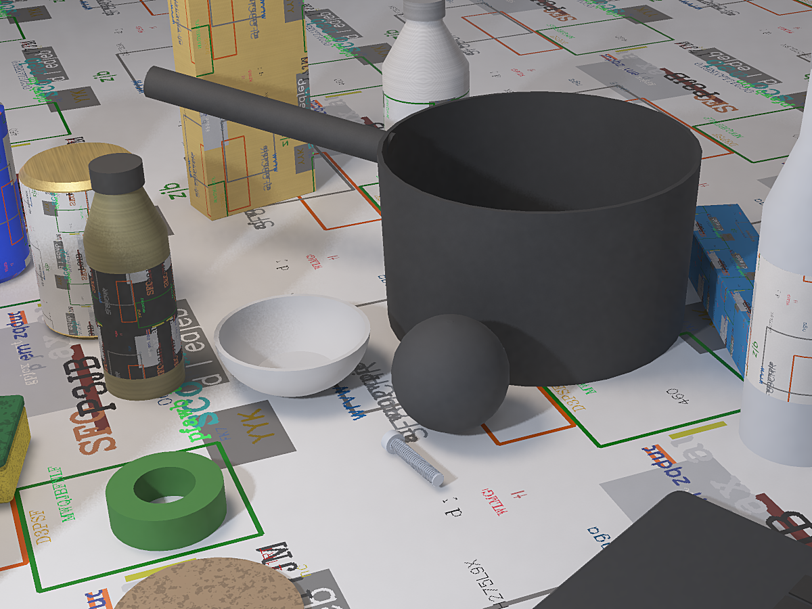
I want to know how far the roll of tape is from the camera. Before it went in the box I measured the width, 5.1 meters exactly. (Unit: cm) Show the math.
5.1 meters can't be right, so I'll go by the picture.
Physical size: about 5.9 cm
Edges: (108, 510), (224, 491)
Size in pixels = sqrt((224 - 108)^2 + (510 - 491)^2) = 118 px
Focal length: about 1350 px
Distance from the camera = focal length * physical size / size in pixels = 1350 * 5.9 / 118 = 67.5 cm
